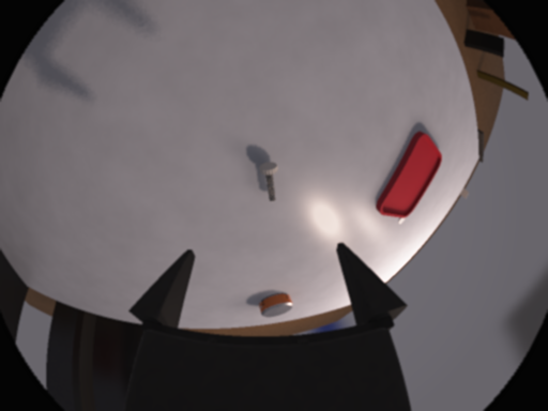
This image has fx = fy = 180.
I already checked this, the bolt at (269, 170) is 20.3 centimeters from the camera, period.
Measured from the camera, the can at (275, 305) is 42.5 centimeters away.
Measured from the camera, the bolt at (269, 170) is 20.3 centimeters away.
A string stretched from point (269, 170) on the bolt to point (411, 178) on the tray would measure 34.7 centimeters.
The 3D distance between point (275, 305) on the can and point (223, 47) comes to 51.3 centimeters.
